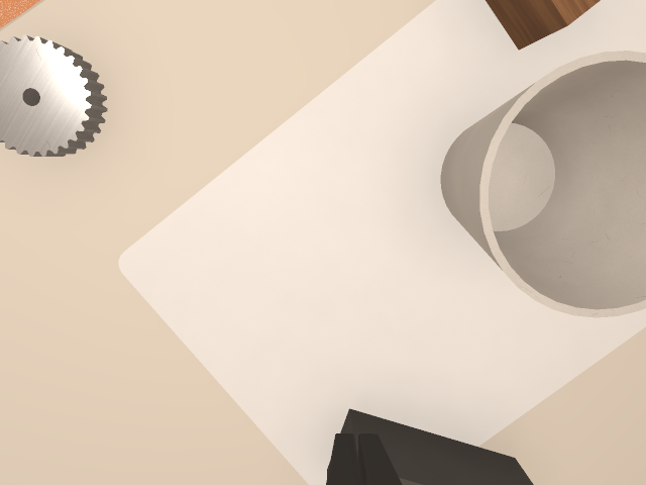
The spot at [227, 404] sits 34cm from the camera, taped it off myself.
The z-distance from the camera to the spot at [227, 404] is 34cm.
